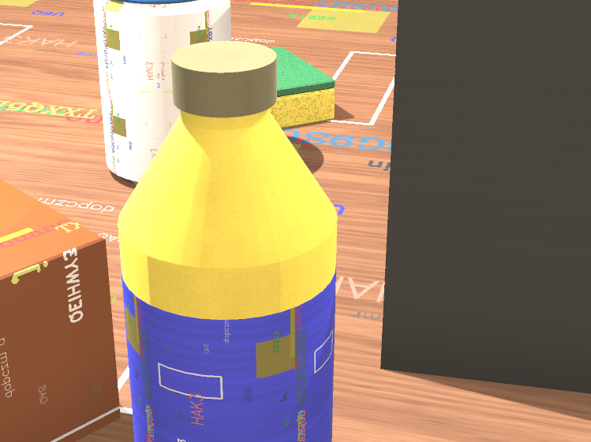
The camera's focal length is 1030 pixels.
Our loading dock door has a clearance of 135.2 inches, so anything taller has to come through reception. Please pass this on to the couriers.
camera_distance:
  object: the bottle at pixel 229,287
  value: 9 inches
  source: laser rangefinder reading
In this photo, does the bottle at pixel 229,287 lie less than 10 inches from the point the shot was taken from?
Yes
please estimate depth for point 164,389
~9.7 inches
